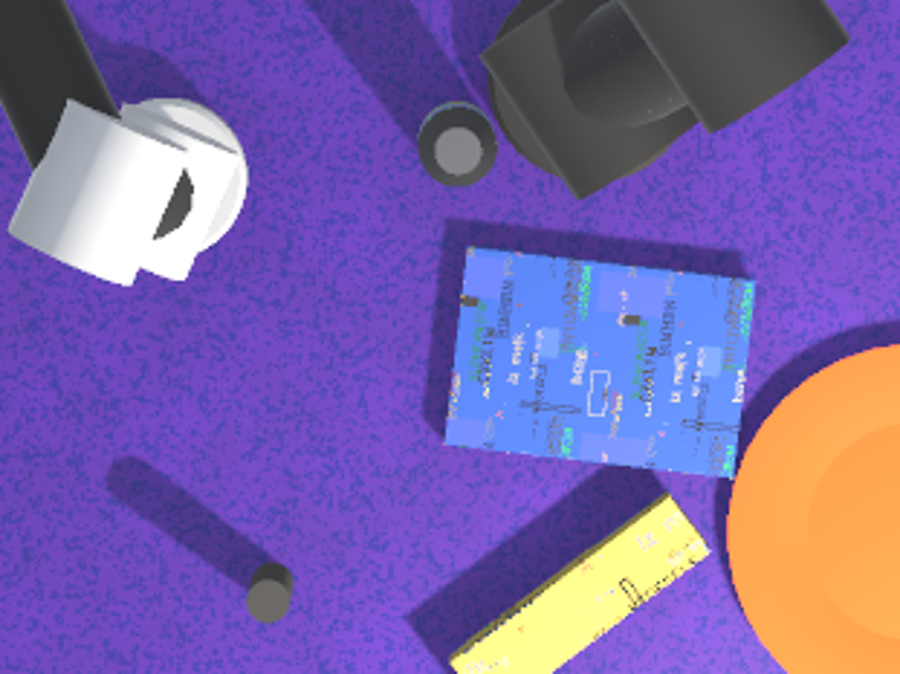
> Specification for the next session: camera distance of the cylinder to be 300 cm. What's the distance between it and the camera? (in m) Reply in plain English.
Roughly 3.35 m.
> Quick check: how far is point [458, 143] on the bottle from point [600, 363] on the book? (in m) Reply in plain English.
Looks like 0.23 m.
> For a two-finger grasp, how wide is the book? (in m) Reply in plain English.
I'd put it at 0.13 m.
